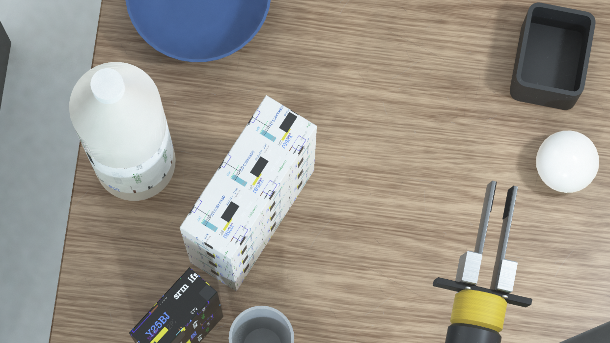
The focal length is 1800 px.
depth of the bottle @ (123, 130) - 1.7 meters
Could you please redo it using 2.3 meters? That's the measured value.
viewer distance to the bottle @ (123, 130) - 2.3 meters
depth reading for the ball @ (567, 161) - 2.6 meters
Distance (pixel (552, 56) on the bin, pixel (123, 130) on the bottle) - 0.7 meters
